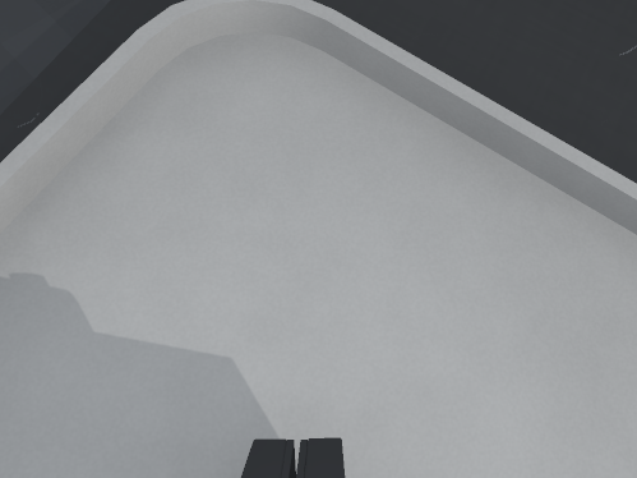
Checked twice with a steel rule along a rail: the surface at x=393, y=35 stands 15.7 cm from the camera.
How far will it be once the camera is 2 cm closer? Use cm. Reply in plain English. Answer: That comes to 13.7 cm.
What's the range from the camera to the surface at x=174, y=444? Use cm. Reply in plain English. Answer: The z-distance from the camera to the surface at x=174, y=444 is 11.5 cm.
